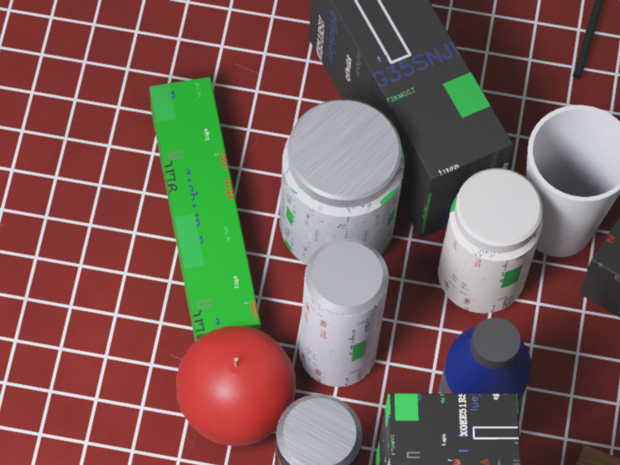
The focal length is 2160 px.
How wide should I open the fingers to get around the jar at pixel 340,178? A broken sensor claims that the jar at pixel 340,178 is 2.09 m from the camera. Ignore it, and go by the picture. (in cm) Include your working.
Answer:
Depth ~ 142.9 cm
Opposite edges: (282, 179), (400, 185)
Apparent size = sqrt((400 - 282)**2 + (185 - 179)**2) = 118 px
True size = depth * apparent size / focal length = 142.9 * 118 / 2160 = 7.8 cm
